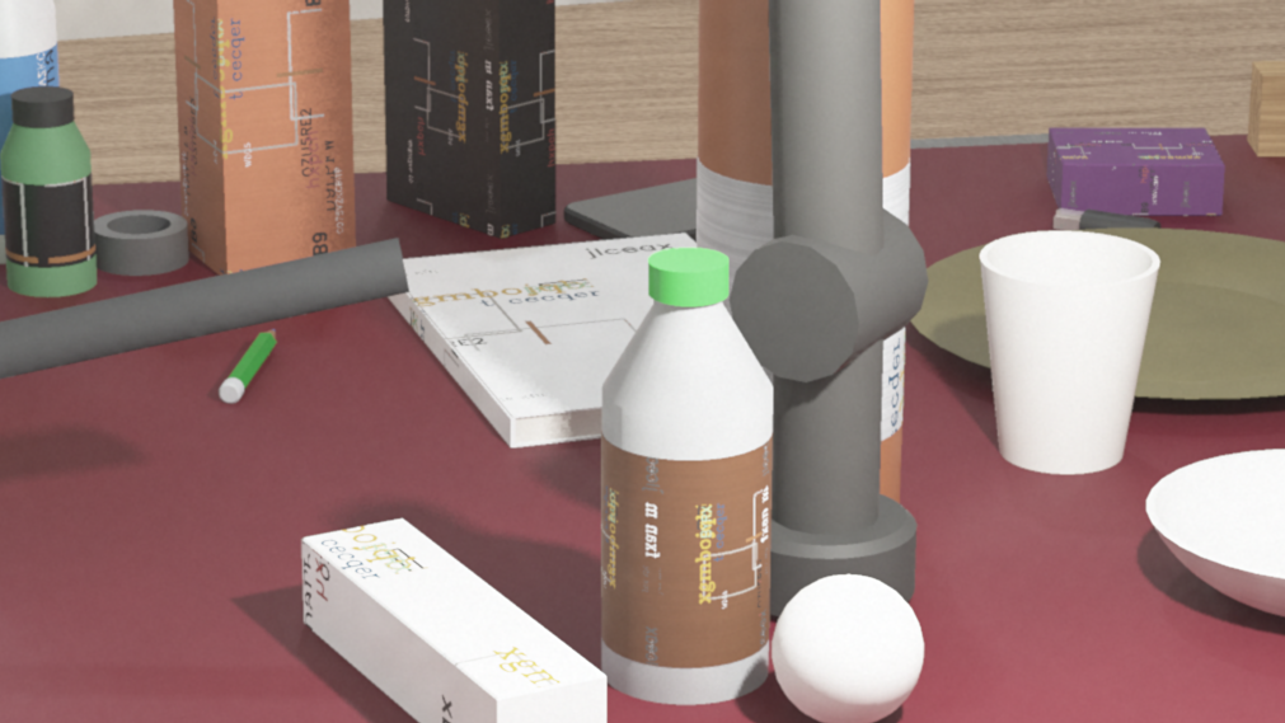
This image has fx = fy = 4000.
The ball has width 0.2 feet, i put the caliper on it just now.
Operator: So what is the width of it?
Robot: It's 0.2 feet, as stated.
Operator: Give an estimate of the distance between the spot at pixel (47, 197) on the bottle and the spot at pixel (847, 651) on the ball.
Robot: 2.3 feet
